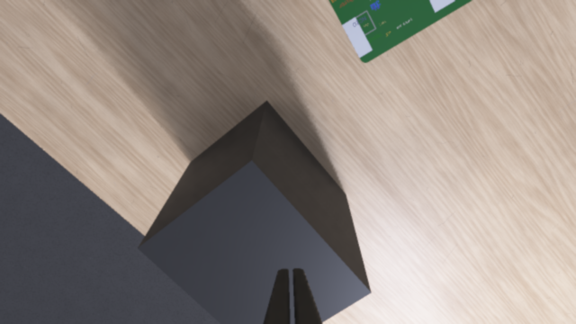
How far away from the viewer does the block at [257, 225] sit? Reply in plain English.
About 6.8 in.
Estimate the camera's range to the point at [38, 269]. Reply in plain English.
Approximately 51.1 in.
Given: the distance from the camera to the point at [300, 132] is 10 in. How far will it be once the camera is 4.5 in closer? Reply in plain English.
That comes to 5.5 in.
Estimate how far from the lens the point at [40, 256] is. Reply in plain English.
The camera is 49.3 in from the point at [40, 256].
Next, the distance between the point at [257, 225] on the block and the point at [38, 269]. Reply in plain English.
Straight line: 53.7 in.
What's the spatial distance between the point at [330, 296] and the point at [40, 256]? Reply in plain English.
Straight line: 52.5 in.
